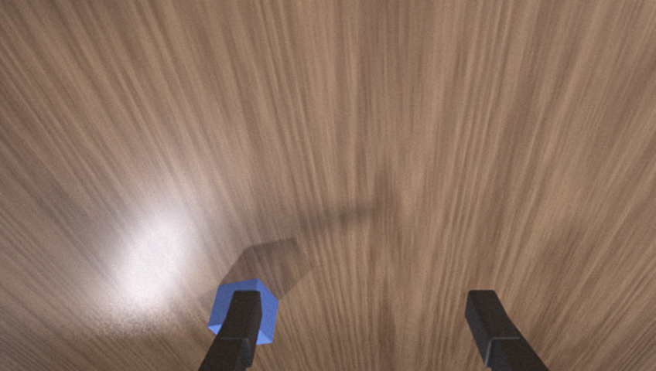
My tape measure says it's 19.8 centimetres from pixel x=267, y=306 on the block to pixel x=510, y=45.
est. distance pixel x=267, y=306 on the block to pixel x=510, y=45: 19.8 centimetres
